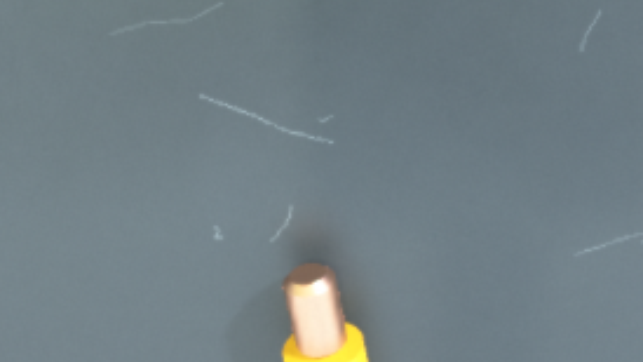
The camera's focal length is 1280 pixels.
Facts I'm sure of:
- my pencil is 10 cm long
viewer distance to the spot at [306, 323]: 19.7 cm.
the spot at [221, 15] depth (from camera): 18.2 cm.
